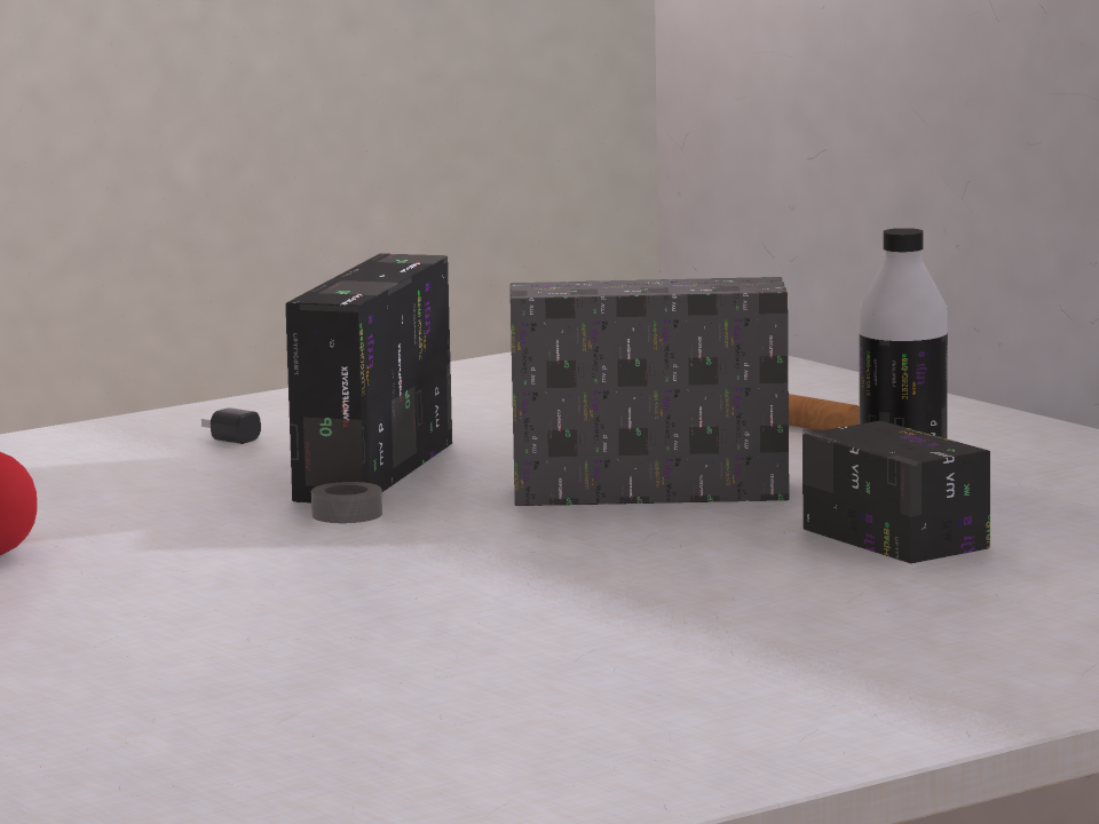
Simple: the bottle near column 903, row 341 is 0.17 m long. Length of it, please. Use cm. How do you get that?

Real size = 17.0 cm (your figure)
So the length is 17.0 cm.
